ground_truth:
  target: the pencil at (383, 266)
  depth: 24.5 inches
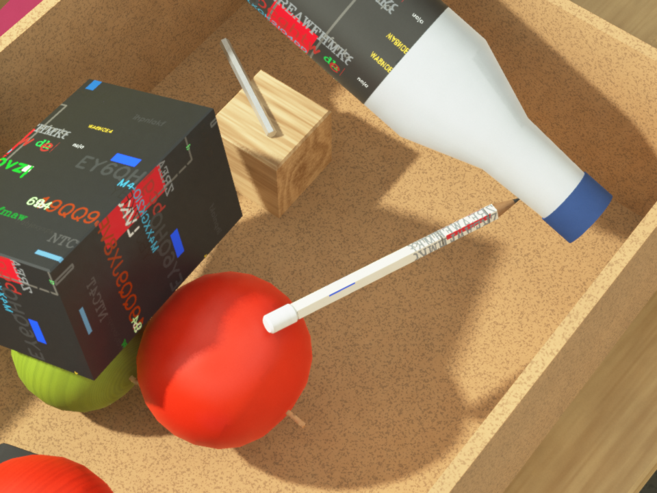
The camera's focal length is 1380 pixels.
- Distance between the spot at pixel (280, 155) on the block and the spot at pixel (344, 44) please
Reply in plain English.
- I get 3.9 inches.
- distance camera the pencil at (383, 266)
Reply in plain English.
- From what you told me, 24.5 inches.
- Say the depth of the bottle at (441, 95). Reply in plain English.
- 24.4 inches from the camera.
